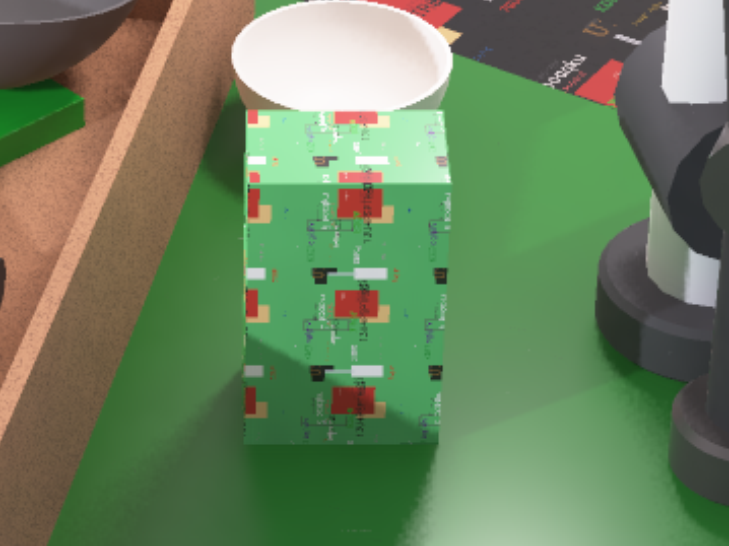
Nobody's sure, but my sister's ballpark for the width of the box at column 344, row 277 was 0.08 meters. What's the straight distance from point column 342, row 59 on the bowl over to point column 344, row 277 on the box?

About 0.34 meters

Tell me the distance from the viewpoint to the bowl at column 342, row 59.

About 2.06 meters

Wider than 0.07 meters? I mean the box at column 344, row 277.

Yep

